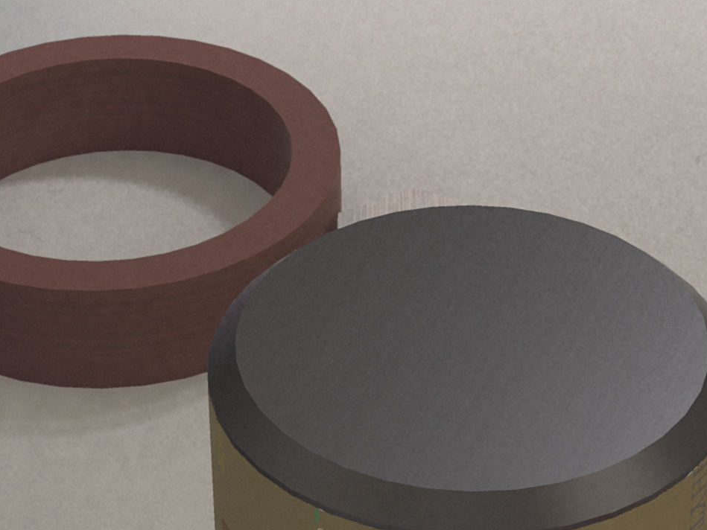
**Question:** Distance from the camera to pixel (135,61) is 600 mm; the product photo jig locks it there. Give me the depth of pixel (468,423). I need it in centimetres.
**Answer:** 37 cm

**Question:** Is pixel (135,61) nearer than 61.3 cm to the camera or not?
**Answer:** yes

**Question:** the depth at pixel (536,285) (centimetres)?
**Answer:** 39.4 cm

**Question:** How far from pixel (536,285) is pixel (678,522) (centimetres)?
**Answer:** 4.1 cm

